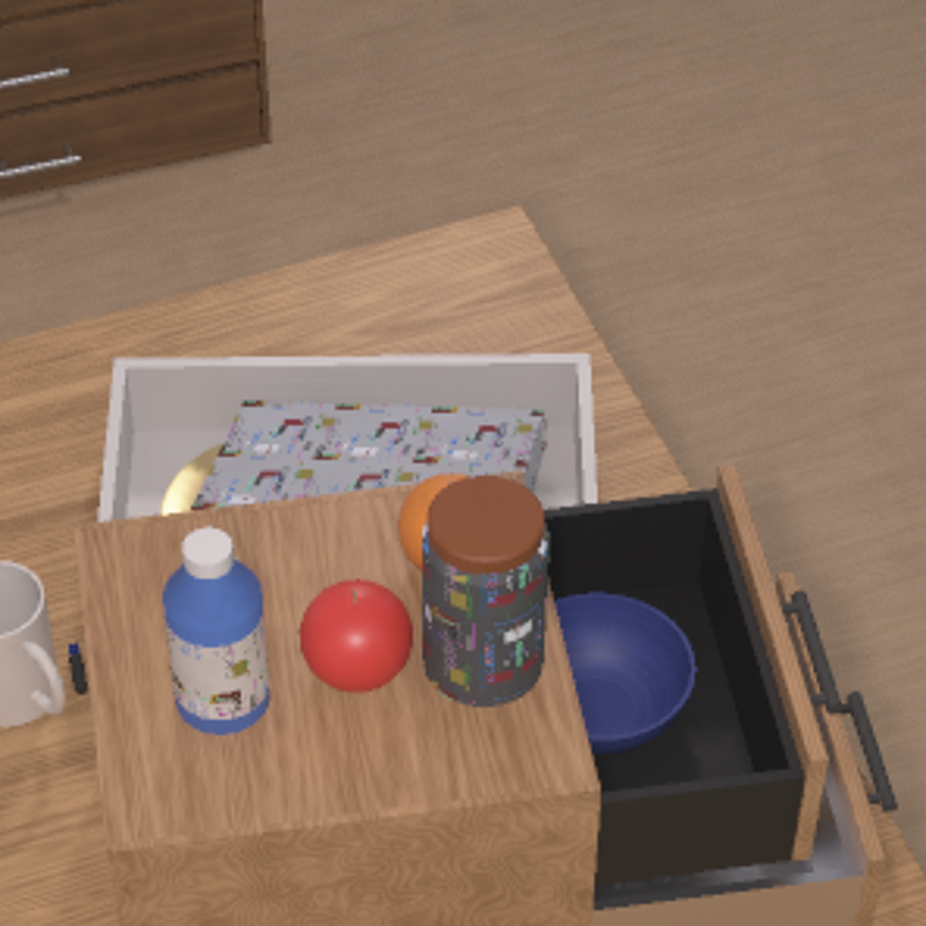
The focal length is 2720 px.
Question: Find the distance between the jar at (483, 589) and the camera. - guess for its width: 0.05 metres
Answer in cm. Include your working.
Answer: Physical size ~ 7.4 cm
Endpoints: (423, 591), (545, 591)
Size in pixels = 545 - 423 = 122 px
Depth = focal length * physical size / size in pixels = 2720 * 7.4 / 122 = 165.0 cm
